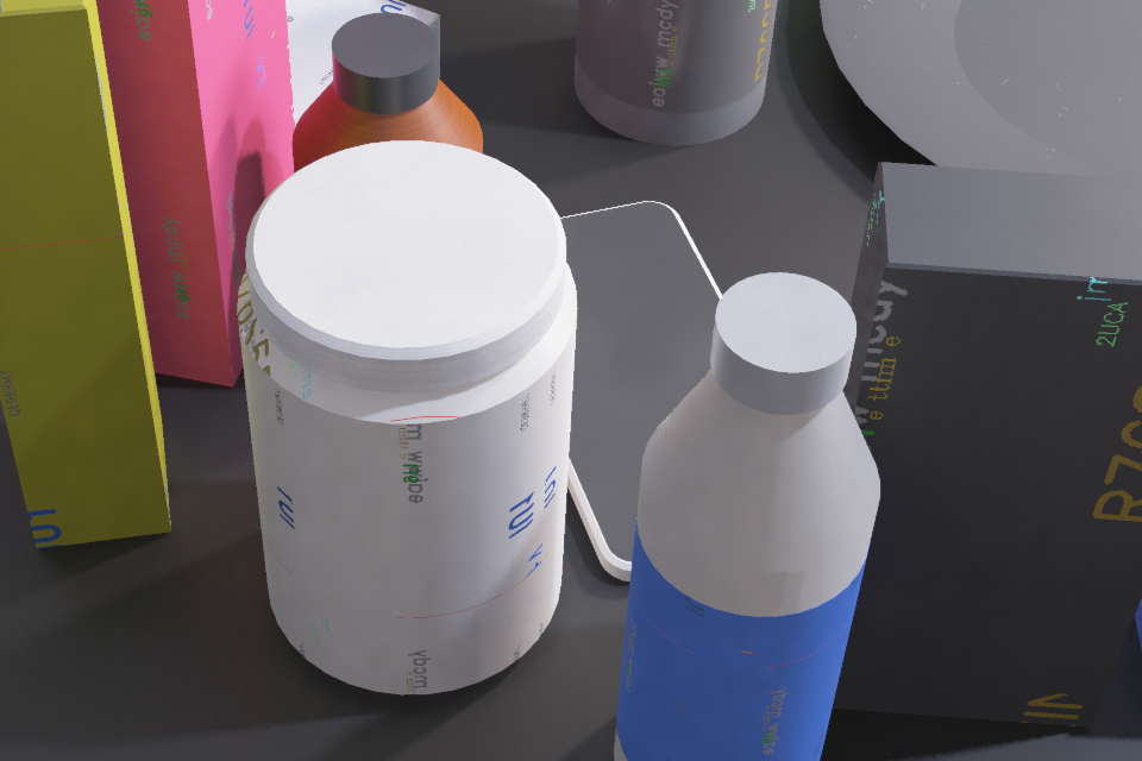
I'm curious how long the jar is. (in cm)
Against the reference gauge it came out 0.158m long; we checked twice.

15.8 cm.

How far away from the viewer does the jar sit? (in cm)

50.3 cm.

